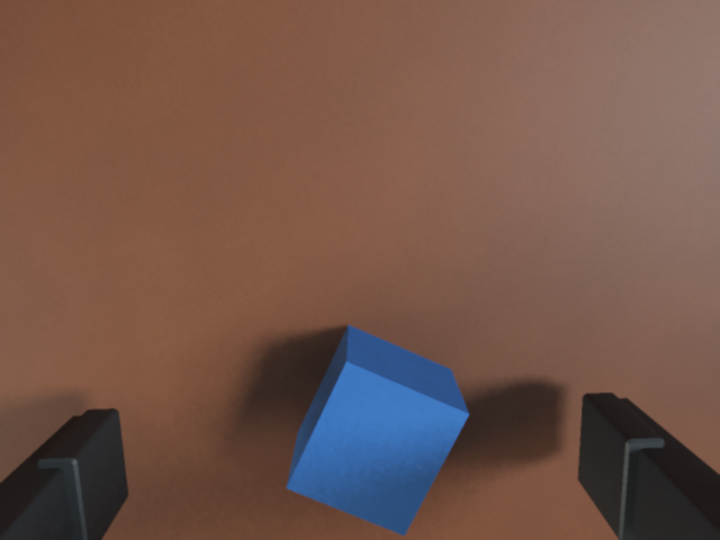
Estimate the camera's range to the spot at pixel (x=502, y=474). 0.14m
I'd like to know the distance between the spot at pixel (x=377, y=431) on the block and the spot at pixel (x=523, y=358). 0.041m
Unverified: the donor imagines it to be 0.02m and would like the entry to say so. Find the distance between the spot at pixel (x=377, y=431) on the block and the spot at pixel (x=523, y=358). 0.041m
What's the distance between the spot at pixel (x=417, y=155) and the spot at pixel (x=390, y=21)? 0.027m
